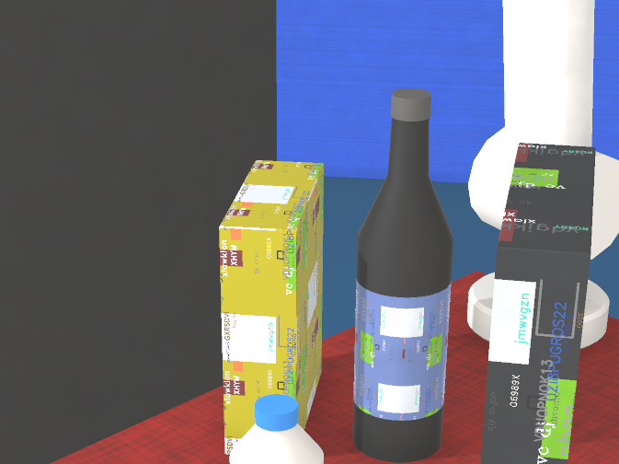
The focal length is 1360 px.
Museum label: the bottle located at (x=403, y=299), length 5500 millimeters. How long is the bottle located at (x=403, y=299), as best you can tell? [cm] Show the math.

5500 millimeters can't be right, so I'll go by the picture.
Depth ≈ 107.9 cm
Edges: (399, 461), (409, 89)
Apparent size = √((409 - 399)² + (461 - 89)²) = 372 px
True size = depth · apparent size / focal length = 107.9 · 372 / 1360 = 29.5 cm
